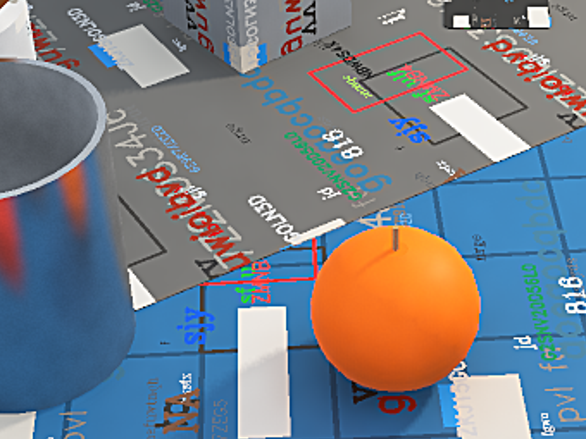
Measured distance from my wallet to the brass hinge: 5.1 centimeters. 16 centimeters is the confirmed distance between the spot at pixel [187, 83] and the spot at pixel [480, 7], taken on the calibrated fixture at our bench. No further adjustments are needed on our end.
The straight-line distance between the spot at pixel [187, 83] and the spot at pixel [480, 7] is 16 centimeters.
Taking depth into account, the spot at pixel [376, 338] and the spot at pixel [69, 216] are 11.7 centimeters apart.
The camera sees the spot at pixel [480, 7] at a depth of 79.6 centimeters.
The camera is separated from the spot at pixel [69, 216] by 54 centimeters.
